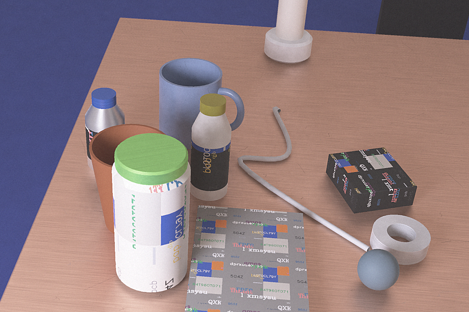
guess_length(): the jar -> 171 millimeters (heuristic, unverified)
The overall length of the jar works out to 163 millimeters.
